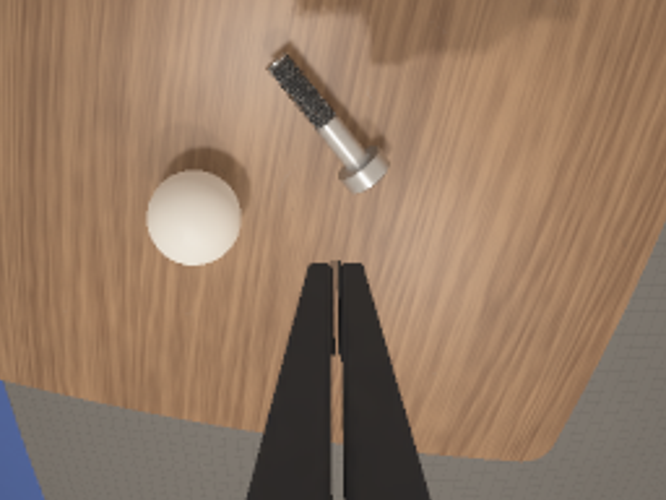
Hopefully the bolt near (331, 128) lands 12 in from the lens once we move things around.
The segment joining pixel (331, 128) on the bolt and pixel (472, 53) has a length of 3 in.
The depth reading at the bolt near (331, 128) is 11 in.
